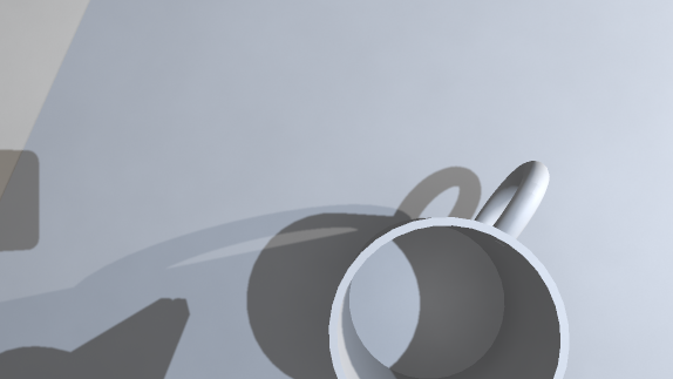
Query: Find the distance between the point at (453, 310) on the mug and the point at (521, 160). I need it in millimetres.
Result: 85 millimeters.
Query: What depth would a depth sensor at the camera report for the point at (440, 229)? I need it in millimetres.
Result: 278 millimeters.
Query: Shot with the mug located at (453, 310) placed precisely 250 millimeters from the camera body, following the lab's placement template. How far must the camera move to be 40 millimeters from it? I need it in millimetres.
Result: 210 millimeters.
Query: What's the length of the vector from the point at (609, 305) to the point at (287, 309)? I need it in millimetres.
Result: 149 millimeters.
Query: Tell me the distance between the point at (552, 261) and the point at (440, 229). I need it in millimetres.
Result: 54 millimeters.
